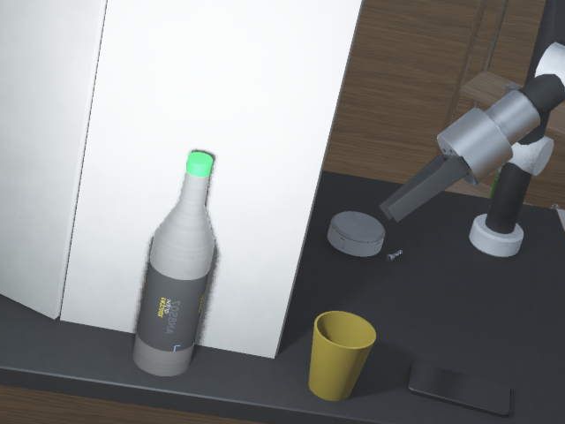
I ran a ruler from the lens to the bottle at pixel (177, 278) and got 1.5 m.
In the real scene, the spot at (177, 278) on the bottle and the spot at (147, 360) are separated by 0.11 m, point to point.
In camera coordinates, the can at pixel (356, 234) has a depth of 1.84 m.
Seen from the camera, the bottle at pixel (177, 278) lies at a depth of 1.5 m.
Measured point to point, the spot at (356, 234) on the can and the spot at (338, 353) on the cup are 0.33 m apart.
